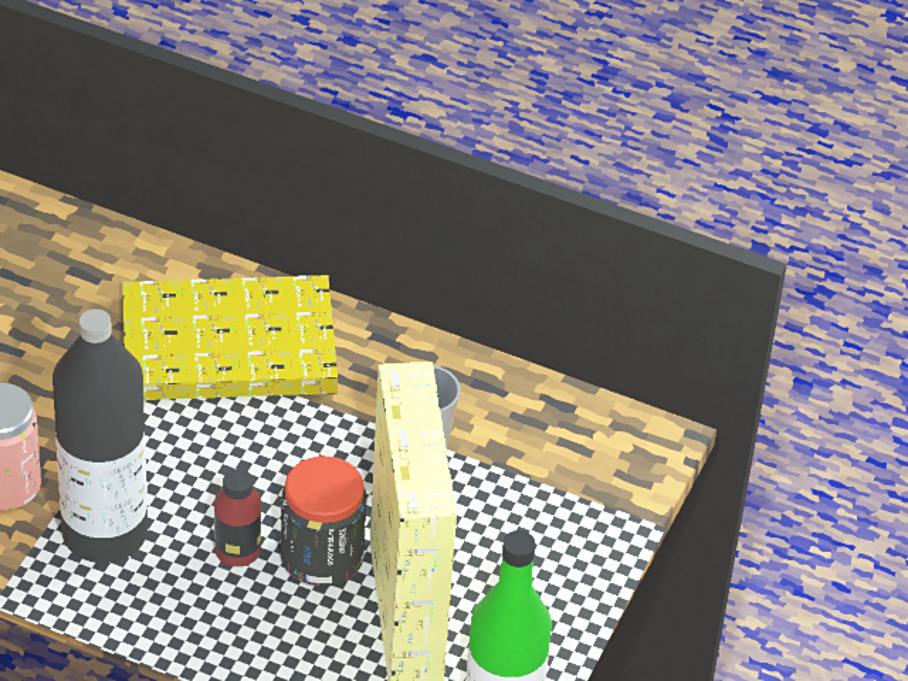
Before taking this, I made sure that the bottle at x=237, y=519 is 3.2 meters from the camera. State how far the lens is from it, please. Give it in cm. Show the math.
Depth = 320.0 cm (your figure)
There's nothing to calculate: the depth is 320.0 cm.
